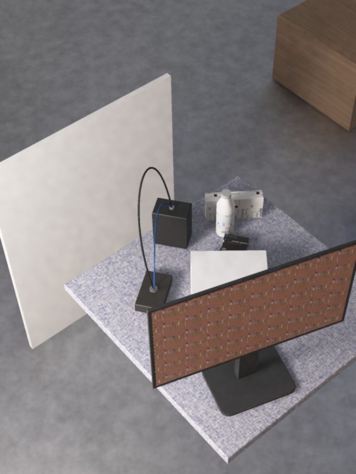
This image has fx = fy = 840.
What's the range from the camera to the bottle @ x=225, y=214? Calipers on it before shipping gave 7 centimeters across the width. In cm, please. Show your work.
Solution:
Real span ≈ 7.0 cm, as given
Edge pixels: (216, 213), (234, 213)
Span in pixels = 234 − 216 = 18 px
Depth = focal length × real span ÷ span in pixels = 840 × 7.0 ÷ 18 = 326.7 cm
